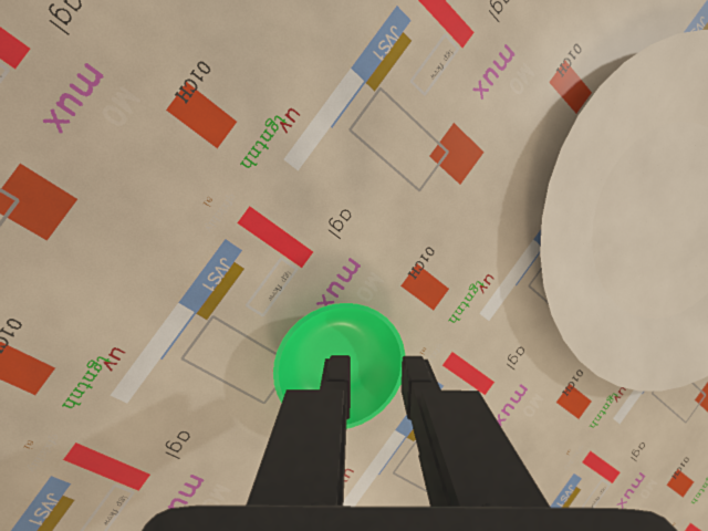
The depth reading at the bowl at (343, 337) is 22 centimeters.
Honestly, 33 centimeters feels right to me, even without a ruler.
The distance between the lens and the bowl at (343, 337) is 22 centimeters.
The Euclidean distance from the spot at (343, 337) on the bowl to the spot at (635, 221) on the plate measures 24 centimeters.
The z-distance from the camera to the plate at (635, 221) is 26 centimeters.
